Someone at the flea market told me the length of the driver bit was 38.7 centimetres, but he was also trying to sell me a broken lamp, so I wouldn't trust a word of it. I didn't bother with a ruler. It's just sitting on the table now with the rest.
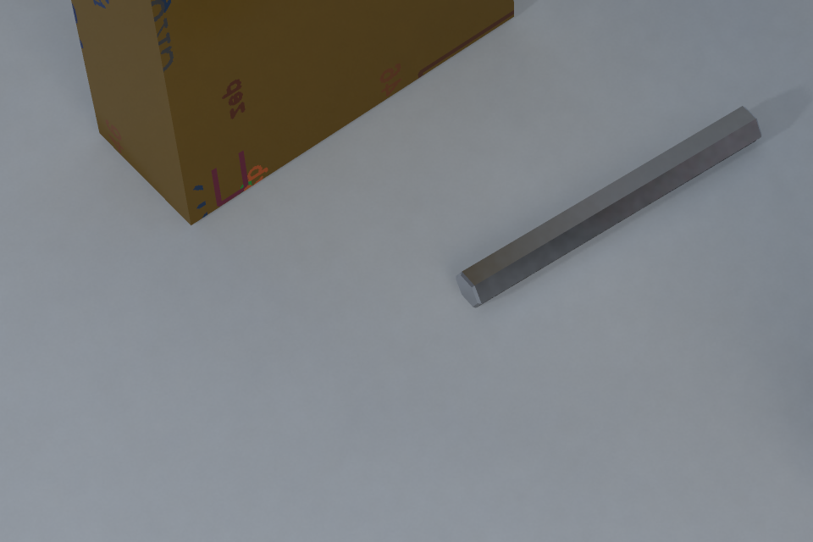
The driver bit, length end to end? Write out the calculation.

Distance ≈ 62.2 cm
Endpoints: (461, 294), (756, 118)
Apparent size = sqrt((756 - 461)^2 + (294 - 118)^2) = 344 px
Focal length ≈ 2800 px
Physical size = distance * apparent size / focal length = 62.2 * 344 / 2800 = 7.6 cm
